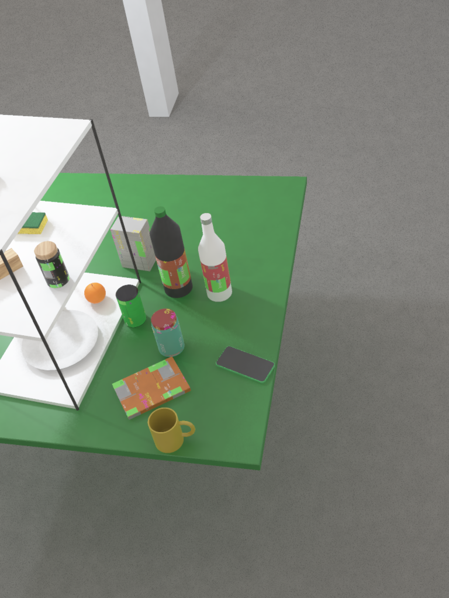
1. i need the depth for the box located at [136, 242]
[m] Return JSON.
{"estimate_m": 2.12}
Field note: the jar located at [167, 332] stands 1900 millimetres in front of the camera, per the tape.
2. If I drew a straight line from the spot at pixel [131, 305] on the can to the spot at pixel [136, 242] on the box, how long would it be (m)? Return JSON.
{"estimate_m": 0.24}
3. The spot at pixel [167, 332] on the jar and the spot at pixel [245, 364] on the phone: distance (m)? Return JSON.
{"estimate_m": 0.23}
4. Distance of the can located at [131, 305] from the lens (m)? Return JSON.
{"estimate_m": 2.01}
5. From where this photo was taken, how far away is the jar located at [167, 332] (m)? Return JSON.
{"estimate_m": 1.9}
